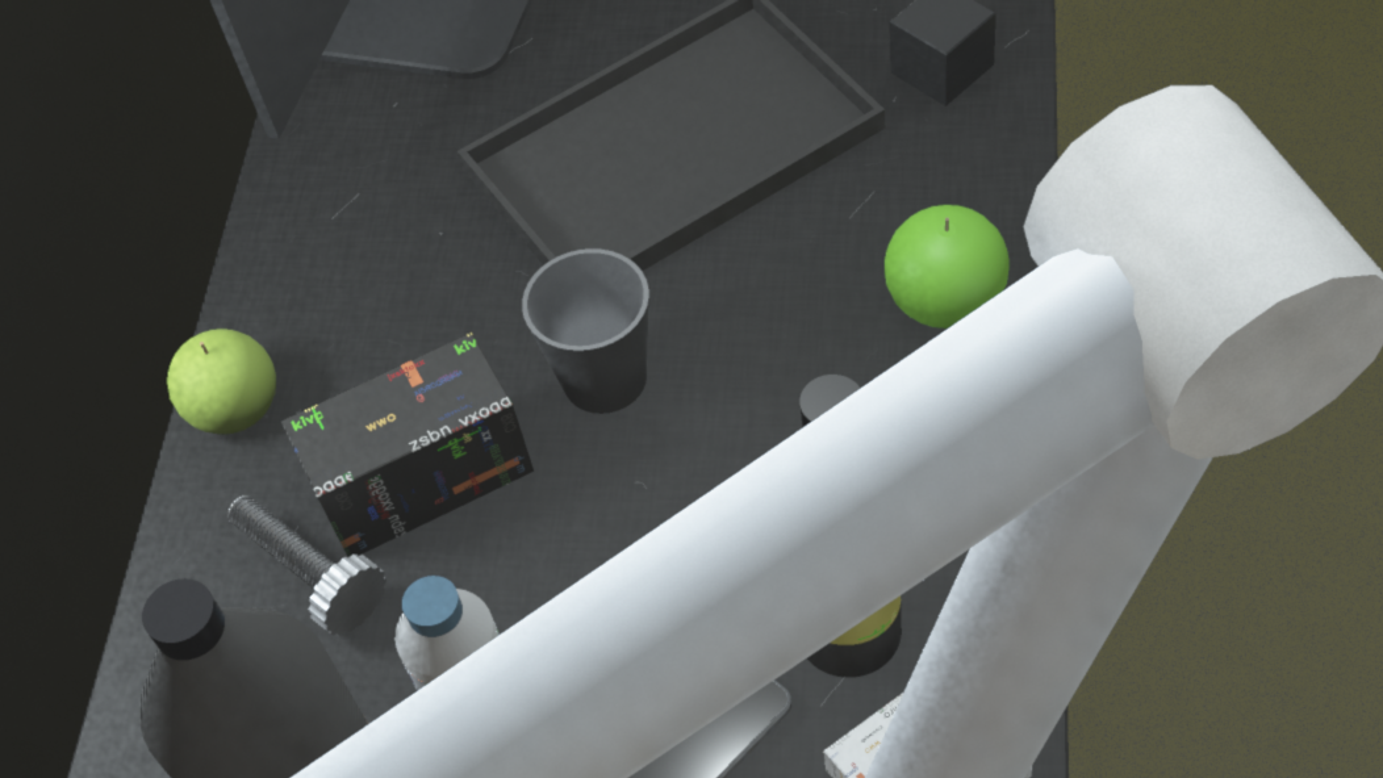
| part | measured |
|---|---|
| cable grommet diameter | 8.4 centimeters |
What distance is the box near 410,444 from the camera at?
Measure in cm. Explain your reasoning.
True span ≈ 12.5 cm
Edges: (314, 491), (508, 398)
Span in pixels = √((508 - 314)² + (491 - 398)²) = 215 px
Focal length ≈ 1890 px
Depth = focal length · true span / span in pixels = 1890 · 12.5 / 215 = 109.9 cm
